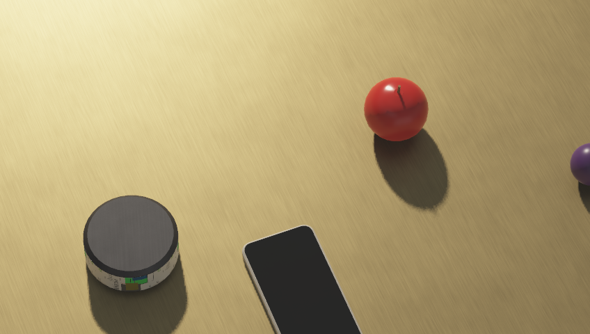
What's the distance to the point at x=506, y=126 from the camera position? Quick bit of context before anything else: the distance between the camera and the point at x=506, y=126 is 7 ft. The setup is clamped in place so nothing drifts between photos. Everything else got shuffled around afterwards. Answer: 7 ft
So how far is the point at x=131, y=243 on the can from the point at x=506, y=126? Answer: 1.5 ft
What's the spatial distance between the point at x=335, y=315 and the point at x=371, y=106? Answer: 0.8 ft
